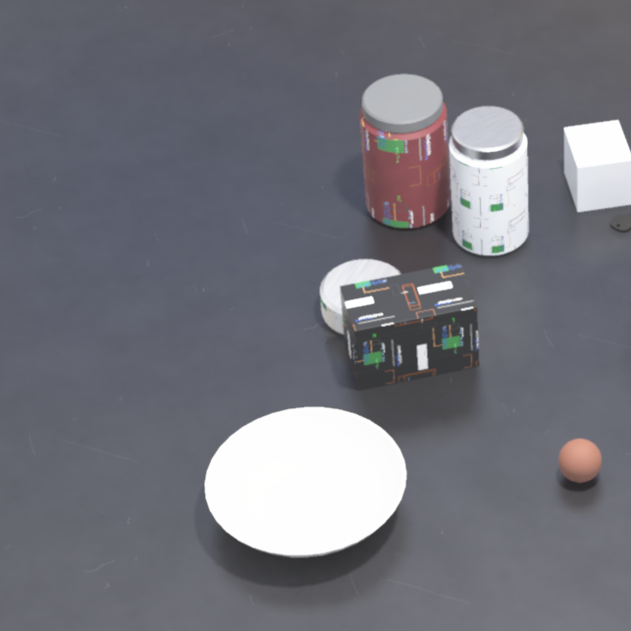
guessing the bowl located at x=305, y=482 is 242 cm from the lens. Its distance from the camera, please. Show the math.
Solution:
Physical span ≈ 18.1 cm
Edges: (205, 482), (404, 482)
Span in pixels = 404 - 205 = 199 px
Focal length ≈ 2410 px
Depth = focal length × physical span / span in pixels = 2410 × 18.1 / 199 = 219.2 cm
